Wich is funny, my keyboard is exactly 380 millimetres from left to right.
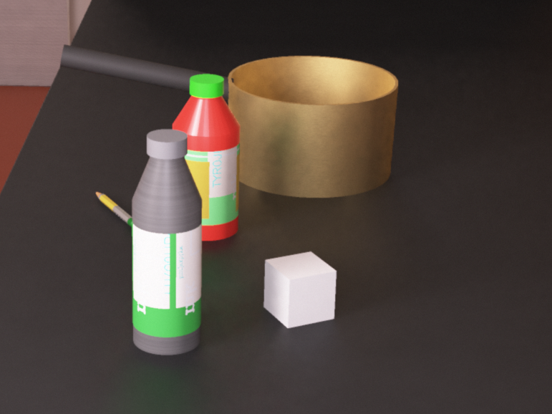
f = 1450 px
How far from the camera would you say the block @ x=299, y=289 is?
The block @ x=299, y=289 sits 1136 millimetres from the camera.
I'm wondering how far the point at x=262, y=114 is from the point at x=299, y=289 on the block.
A string stretched from the point at x=299, y=289 on the block to the point at x=262, y=114 would measure 299 millimetres.
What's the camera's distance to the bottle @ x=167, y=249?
The distance between the lens and the bottle @ x=167, y=249 is 1063 millimetres.
